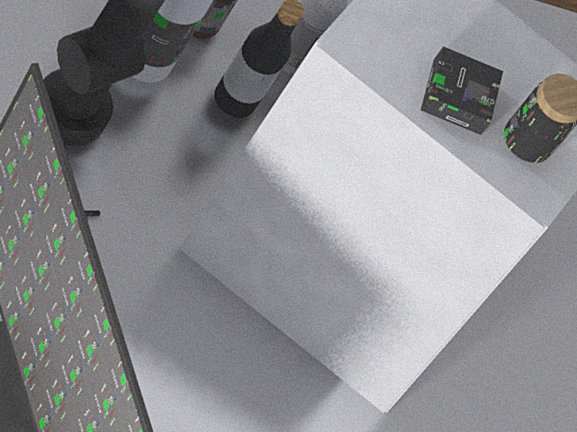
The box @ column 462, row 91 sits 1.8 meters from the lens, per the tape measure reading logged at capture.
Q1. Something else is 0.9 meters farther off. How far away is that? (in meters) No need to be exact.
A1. 2.7 meters

